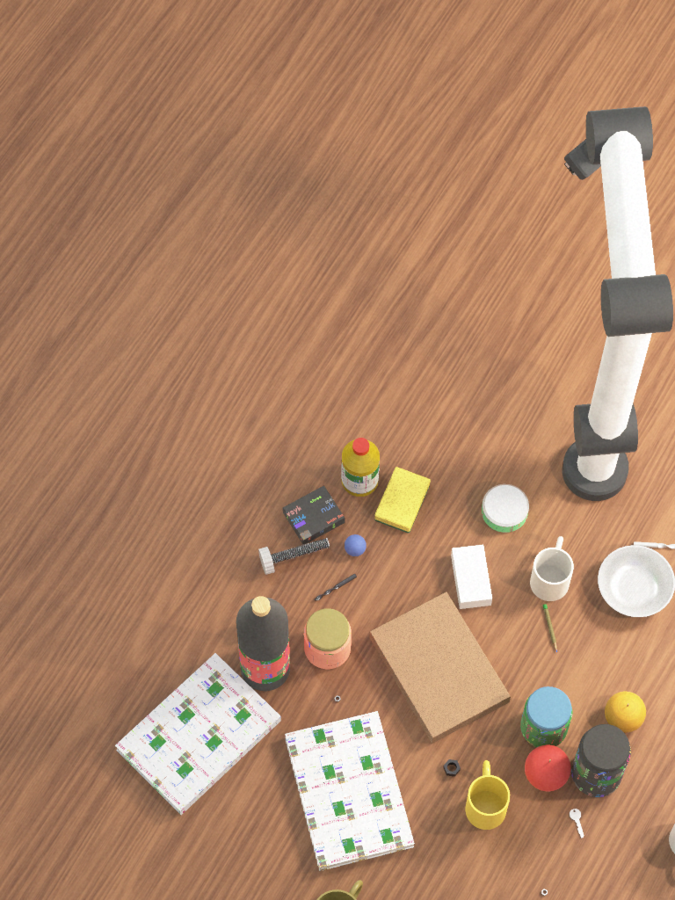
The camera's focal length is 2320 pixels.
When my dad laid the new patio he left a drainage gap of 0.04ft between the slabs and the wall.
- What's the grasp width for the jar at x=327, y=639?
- 0.3ft
